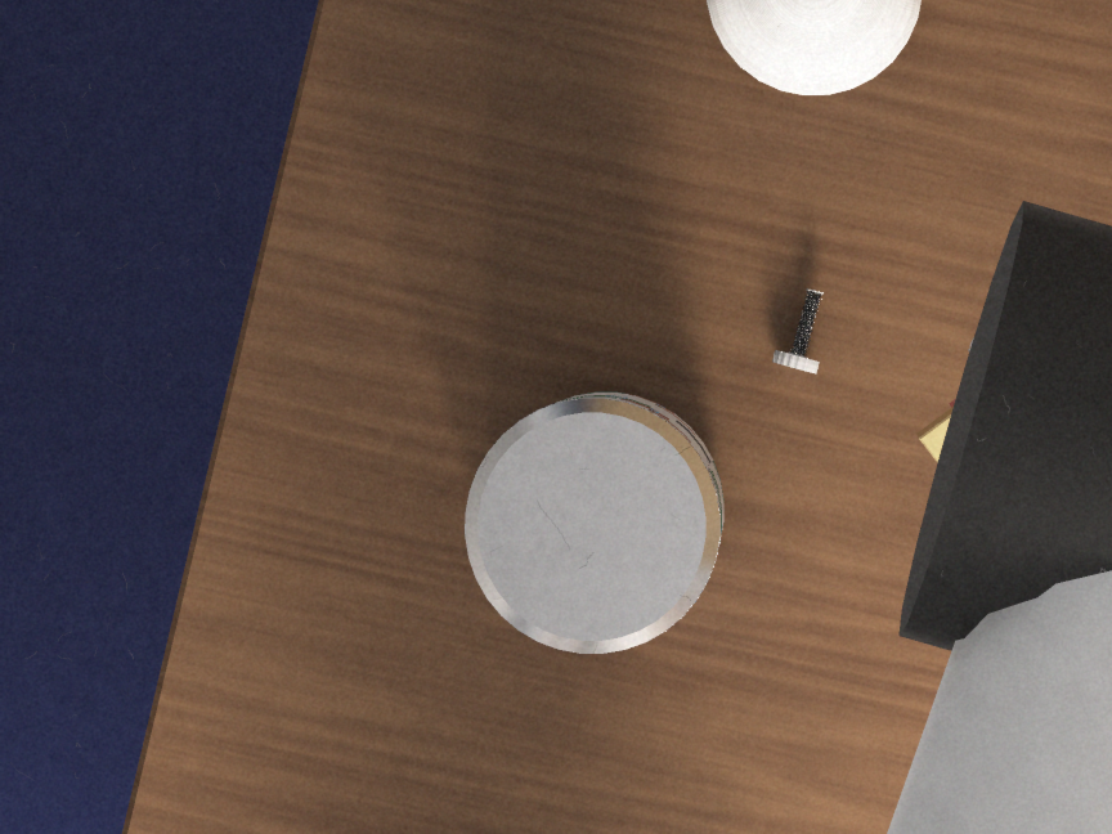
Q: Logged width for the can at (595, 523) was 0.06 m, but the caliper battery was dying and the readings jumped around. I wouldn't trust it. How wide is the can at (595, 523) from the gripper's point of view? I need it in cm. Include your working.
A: Distance from the camera ≈ 122.8 cm
Edges: (465, 523), (722, 523)
Size in the image = 722 − 465 = 257 px
Focal length ≈ 4250 px
Real size = distance from the camera × size in the image / focal length = 122.8 × 257 / 4250 = 7.4 cm
